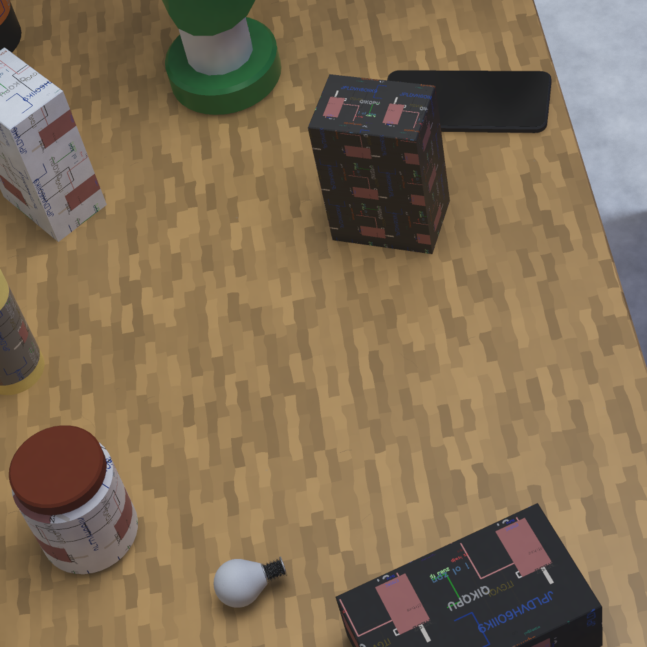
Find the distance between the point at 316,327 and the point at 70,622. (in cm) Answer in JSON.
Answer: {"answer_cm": 33.8}
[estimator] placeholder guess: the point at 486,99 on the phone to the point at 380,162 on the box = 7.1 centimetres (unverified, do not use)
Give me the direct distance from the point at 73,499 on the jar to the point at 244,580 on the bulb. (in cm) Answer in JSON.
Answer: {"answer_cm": 14.6}
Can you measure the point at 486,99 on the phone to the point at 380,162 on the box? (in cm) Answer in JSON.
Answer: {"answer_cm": 22.3}
